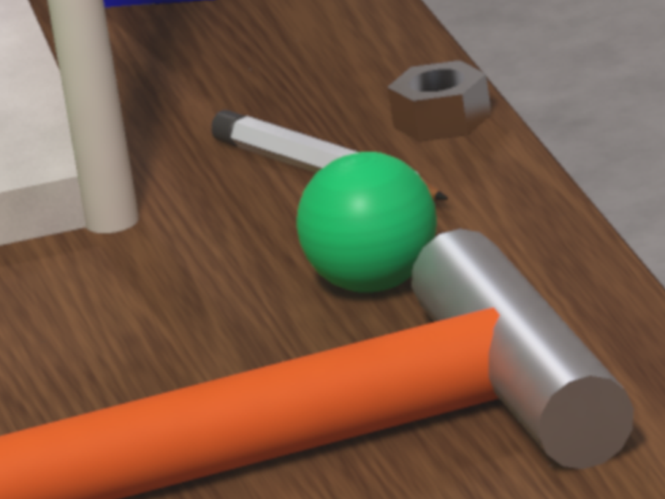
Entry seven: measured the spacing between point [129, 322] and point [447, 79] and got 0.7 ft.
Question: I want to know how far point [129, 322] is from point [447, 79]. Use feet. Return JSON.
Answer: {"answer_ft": 0.7}

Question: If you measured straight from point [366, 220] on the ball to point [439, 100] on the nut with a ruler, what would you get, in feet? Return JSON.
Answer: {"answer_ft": 0.5}

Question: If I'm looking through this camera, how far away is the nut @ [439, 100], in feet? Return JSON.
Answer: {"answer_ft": 9.3}

